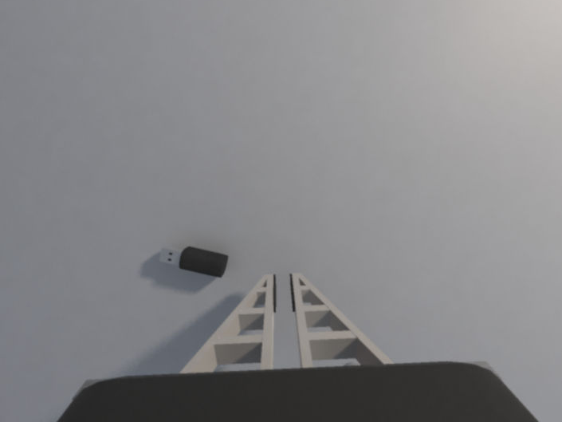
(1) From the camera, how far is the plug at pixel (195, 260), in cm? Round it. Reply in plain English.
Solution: Approximately 13 centimeters.
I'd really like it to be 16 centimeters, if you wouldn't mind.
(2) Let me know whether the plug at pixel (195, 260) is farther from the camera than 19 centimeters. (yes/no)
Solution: no
